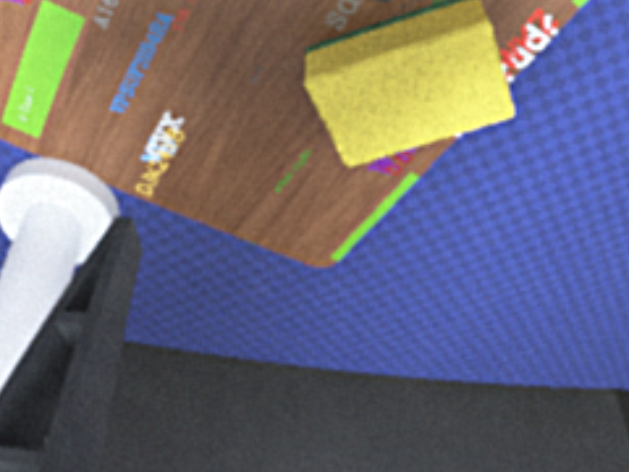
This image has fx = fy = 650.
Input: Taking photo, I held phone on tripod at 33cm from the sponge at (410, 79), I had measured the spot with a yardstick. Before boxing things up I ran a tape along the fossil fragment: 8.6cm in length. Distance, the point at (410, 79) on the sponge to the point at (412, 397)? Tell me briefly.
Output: 48.3cm
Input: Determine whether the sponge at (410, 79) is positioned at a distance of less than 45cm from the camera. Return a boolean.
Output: True
